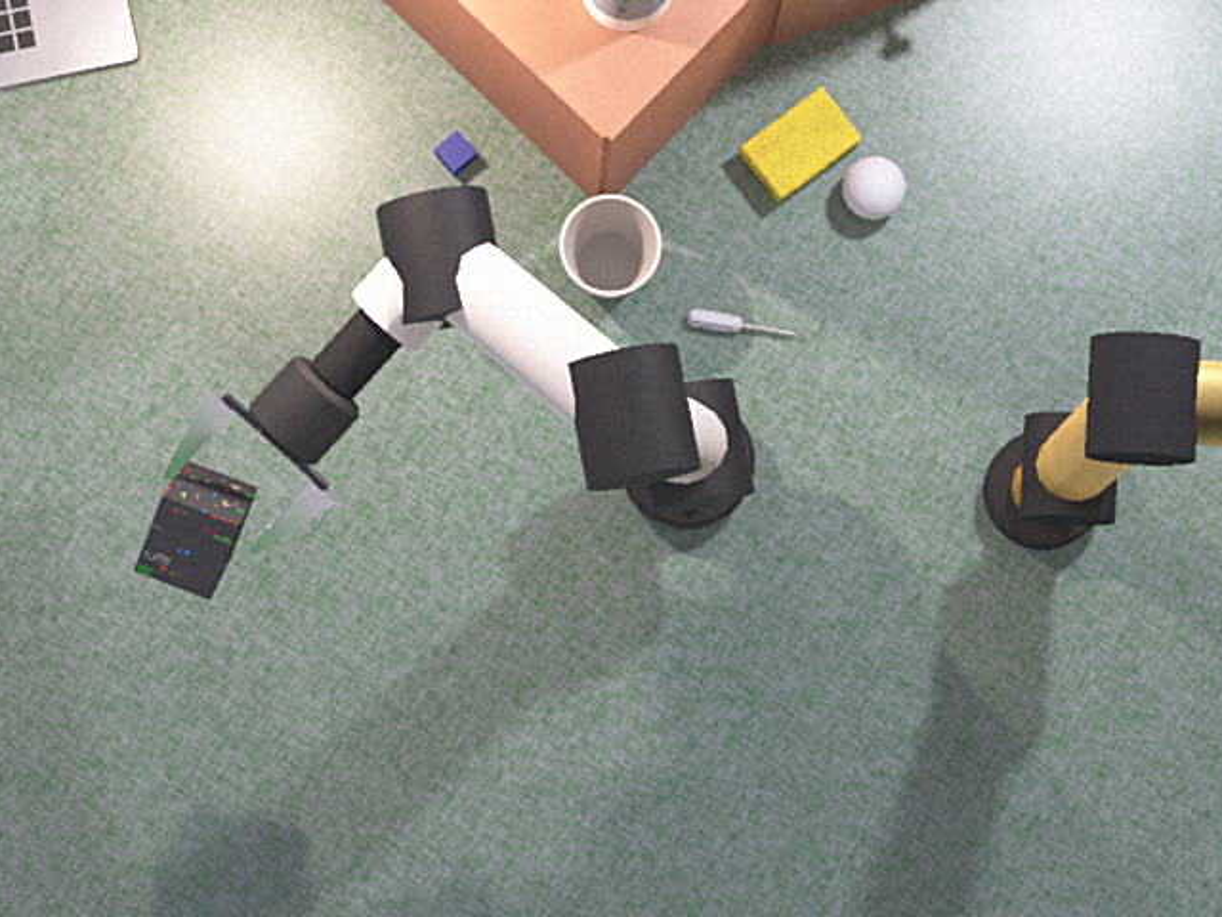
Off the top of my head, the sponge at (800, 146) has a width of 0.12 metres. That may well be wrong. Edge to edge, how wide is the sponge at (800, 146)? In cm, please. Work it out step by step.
Depth: about 351.3 cm
Edges: (779, 117), (820, 172)
Size in the image = sqrt((820 - 779)^2 + (172 - 117)^2) = 69 px
Focal length: about 3900 px
Actual size = depth * size in the image / focal length = 351.3 * 69 / 3900 = 6.2 cm
